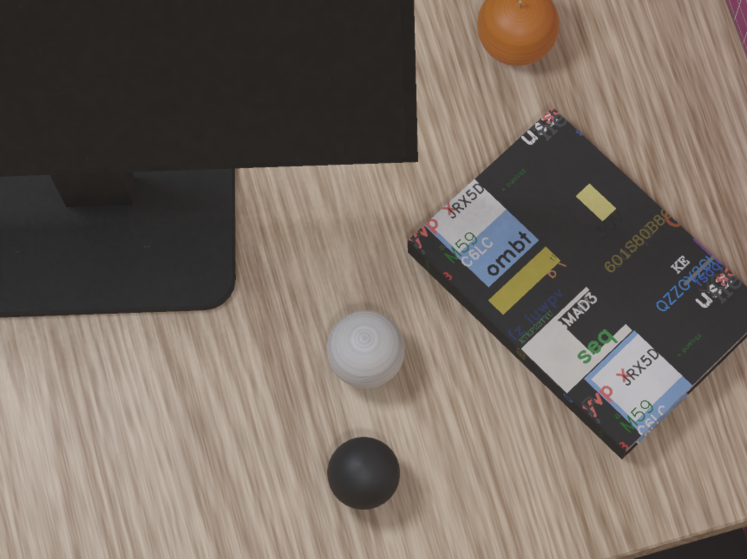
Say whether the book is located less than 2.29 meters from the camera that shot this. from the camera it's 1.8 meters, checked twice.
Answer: yes
